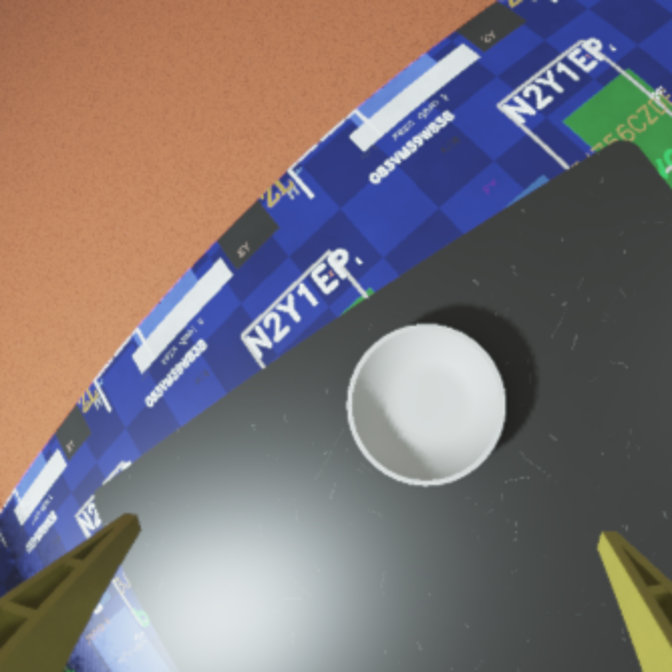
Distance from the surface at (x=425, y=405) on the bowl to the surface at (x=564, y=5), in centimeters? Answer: approx. 34.4 centimeters
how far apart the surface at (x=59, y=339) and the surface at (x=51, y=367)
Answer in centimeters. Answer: approx. 10.1 centimeters
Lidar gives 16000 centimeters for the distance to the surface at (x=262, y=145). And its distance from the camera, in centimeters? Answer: 16000 centimeters can't be right. It looks like about 139 centimeters.
